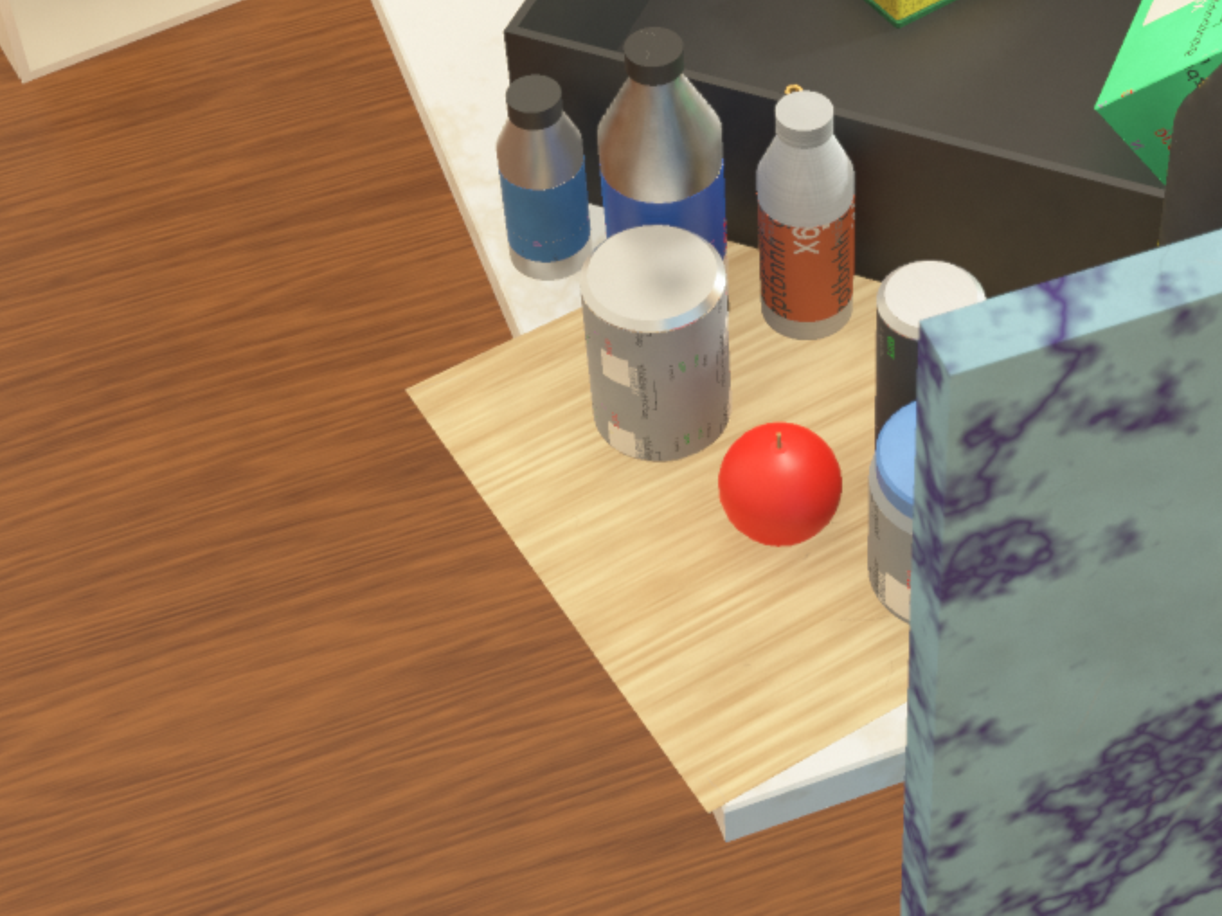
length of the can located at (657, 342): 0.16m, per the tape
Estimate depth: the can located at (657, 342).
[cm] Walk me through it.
True size ≈ 16.0 cm, as given
Edge pixels: (647, 225), (670, 460)
Size in pixels = √((670 - 647)² + (460 - 225)²) = 236 px
Focal length ≈ 2610 px
Depth = focal length · true size / size in pixels = 2610 · 16.0 / 236 = 176.9 cm
